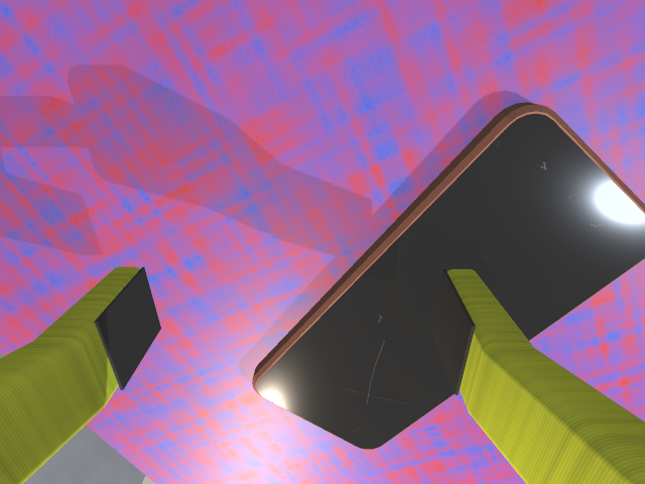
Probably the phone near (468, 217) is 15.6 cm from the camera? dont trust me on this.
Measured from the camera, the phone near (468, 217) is 10.7 cm away.
